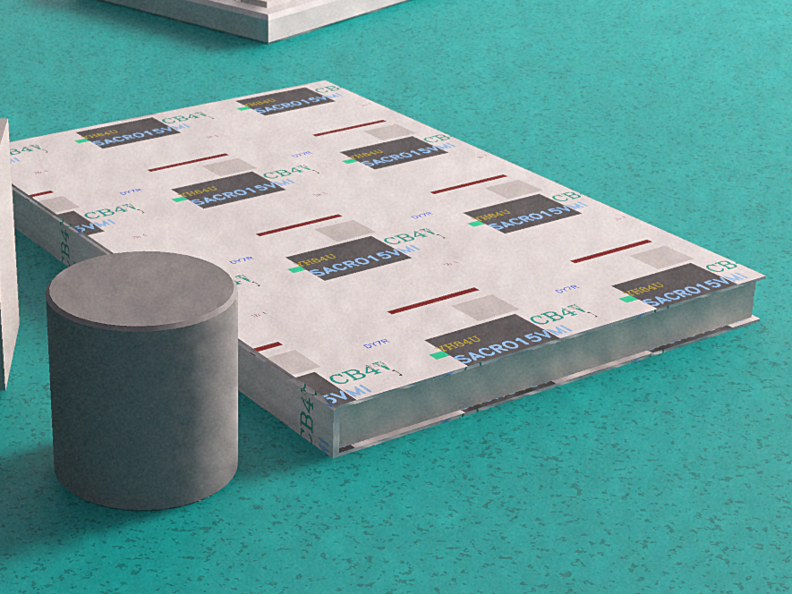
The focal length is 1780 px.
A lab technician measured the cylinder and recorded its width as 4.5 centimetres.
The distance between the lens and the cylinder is 41.4 centimetres.
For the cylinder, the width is 4.5 centimetres.
